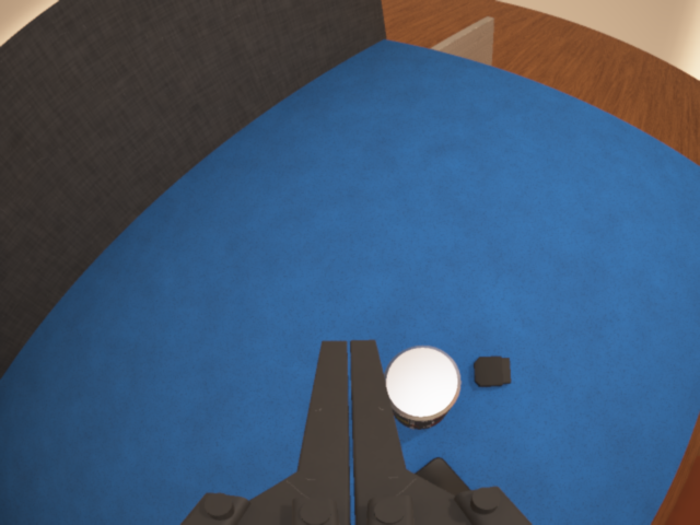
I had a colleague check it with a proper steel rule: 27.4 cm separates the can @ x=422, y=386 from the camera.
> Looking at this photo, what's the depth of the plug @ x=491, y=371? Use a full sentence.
The plug @ x=491, y=371 sits 35.1 cm from the camera.
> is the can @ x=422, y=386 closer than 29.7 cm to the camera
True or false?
true
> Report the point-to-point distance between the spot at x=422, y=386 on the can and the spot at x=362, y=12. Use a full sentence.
The distance from the spot at x=422, y=386 on the can to the spot at x=362, y=12 is 88.9 cm.
